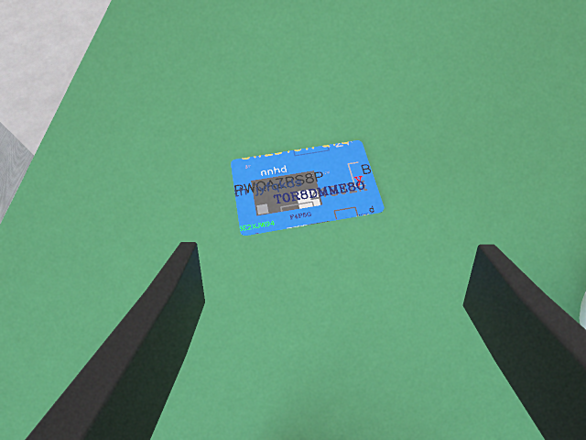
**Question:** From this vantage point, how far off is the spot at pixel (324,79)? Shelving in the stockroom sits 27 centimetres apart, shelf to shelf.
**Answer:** 27.4 centimetres.

